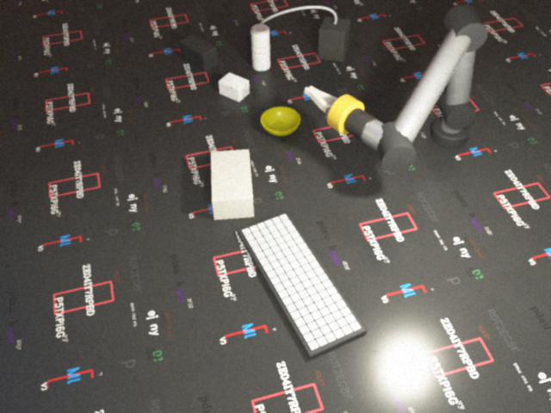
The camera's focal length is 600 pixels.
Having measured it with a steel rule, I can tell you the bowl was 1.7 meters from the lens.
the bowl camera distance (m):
1.7
